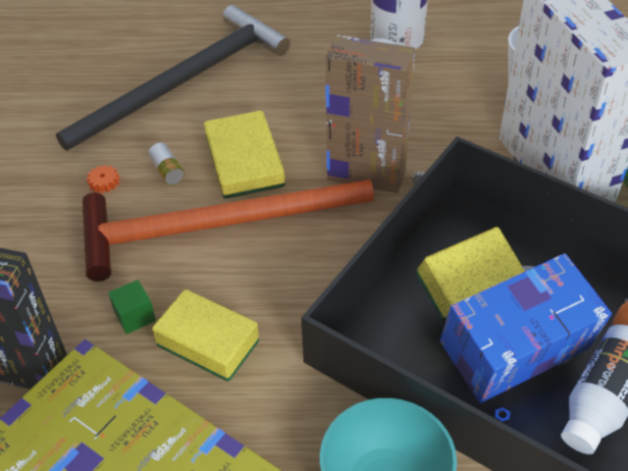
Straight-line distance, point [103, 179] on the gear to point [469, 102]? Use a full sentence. A string stretched from point [103, 179] on the gear to point [469, 102] would measure 18.4 in.
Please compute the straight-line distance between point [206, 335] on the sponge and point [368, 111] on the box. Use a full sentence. Going straight from point [206, 335] on the sponge to point [368, 111] on the box covers 11.6 in.
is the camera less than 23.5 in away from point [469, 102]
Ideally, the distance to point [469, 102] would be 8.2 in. no
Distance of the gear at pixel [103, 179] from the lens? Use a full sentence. Along the camera's viewing axis, the gear at pixel [103, 179] is 41.6 in out.
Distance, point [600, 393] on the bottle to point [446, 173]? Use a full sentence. From point [600, 393] on the bottle to point [446, 173] it is 13 in.
